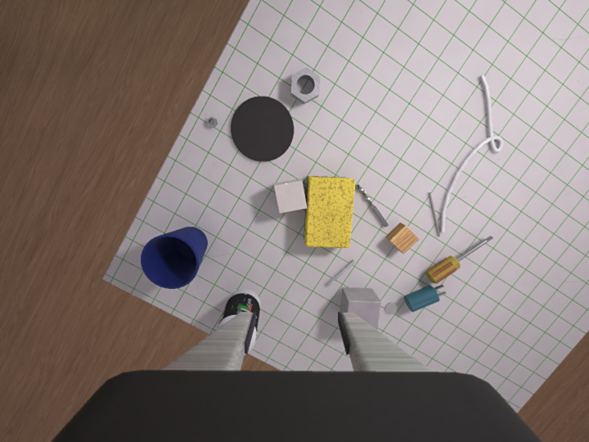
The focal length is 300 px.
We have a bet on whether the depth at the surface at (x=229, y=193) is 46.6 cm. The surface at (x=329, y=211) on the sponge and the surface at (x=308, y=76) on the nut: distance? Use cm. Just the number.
18.6
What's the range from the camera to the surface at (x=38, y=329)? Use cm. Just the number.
141.8
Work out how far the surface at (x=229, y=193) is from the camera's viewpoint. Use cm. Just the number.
45.5
